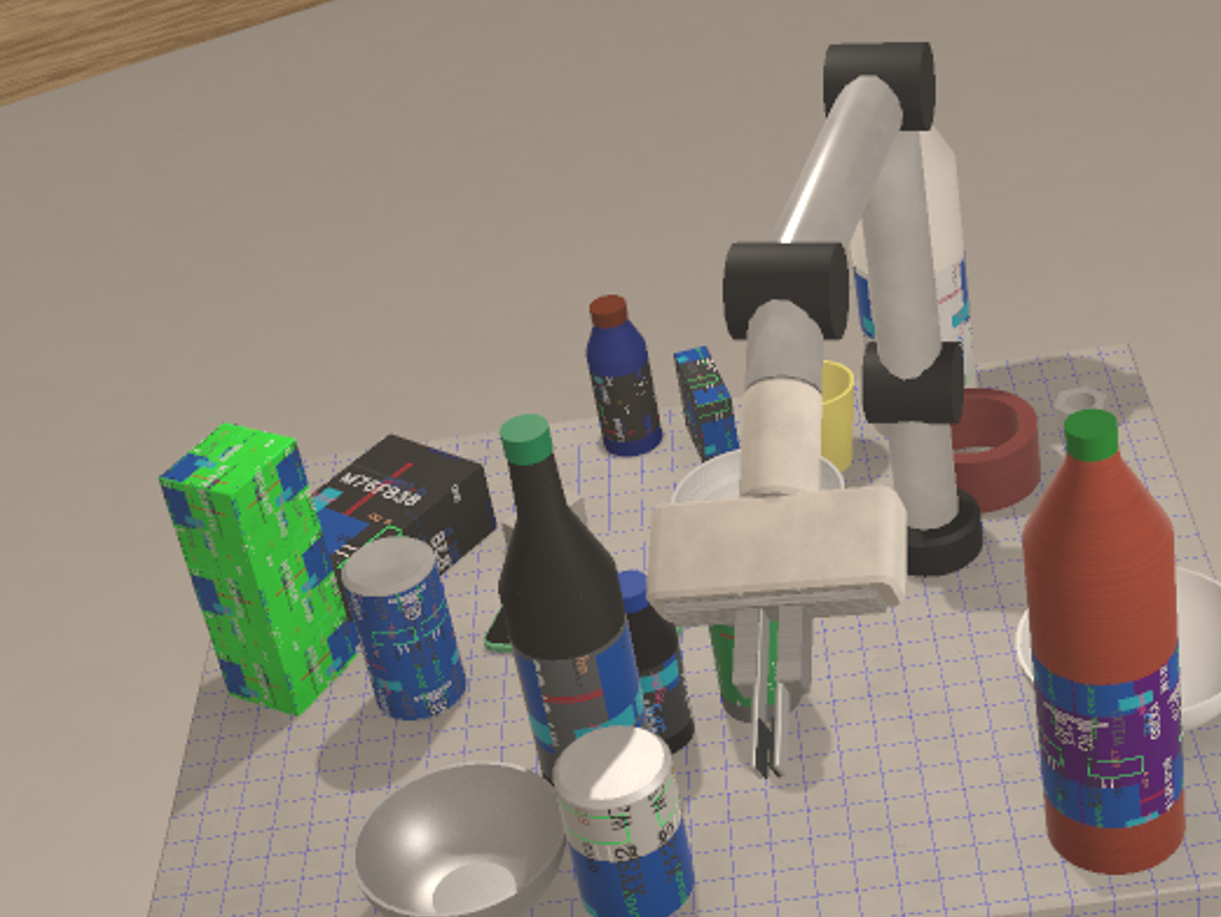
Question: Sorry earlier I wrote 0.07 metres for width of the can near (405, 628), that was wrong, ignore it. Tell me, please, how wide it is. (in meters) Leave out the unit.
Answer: 0.06

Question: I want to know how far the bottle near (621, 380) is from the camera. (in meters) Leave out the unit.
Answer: 1.86

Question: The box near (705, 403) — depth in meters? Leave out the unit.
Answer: 1.82

